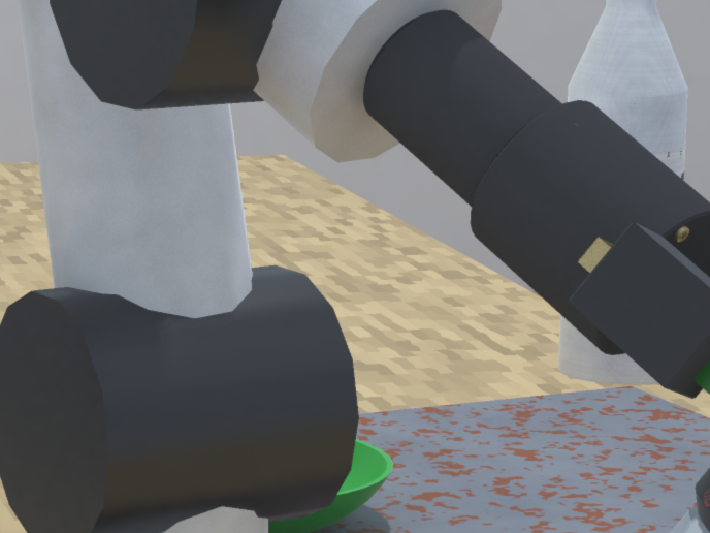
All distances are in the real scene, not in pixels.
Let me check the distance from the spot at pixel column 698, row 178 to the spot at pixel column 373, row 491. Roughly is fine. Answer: 457 centimetres
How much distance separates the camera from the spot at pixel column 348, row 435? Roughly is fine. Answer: 113 centimetres
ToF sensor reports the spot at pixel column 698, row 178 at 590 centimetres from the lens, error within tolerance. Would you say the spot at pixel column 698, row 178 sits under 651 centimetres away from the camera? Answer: Yes
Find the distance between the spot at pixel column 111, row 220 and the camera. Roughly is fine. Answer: 111 centimetres
